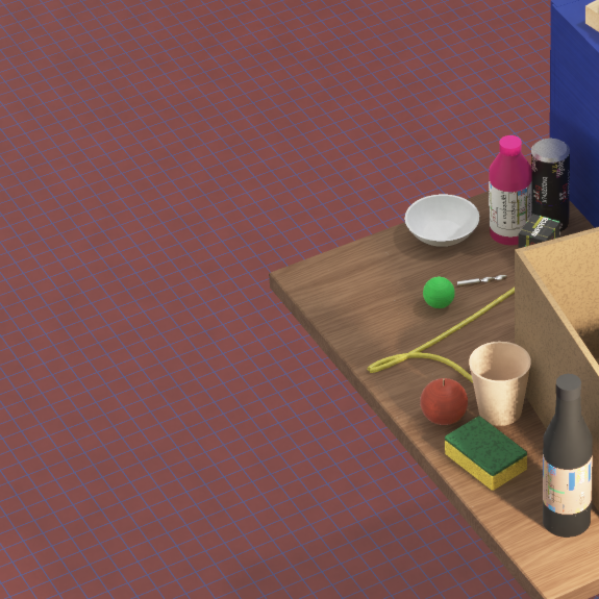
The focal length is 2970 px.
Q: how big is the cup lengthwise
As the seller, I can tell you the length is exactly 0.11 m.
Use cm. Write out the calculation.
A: Actual size = 11.0 cm, as given
No estimate is needed, so the answer is 11.0 cm.
